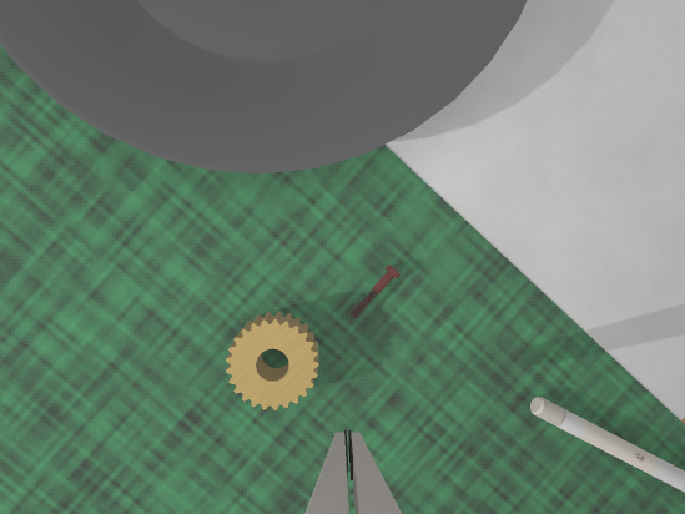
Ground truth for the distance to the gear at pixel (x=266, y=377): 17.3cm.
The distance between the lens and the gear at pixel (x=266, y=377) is 17.3cm.
